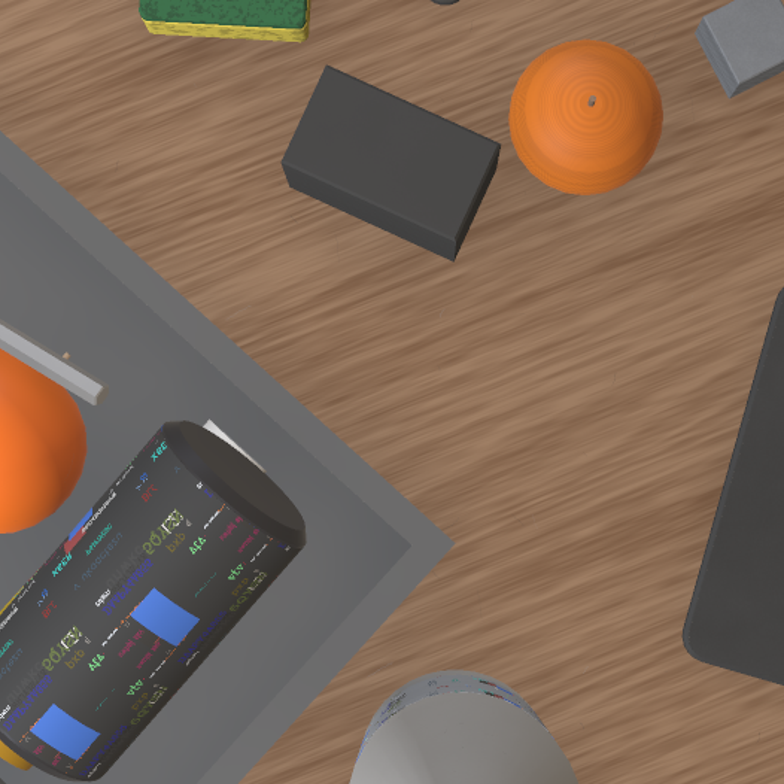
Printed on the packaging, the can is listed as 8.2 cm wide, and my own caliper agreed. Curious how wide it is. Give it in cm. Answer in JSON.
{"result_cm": 8.2}
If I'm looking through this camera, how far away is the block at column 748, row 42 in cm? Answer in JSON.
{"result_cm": 115}
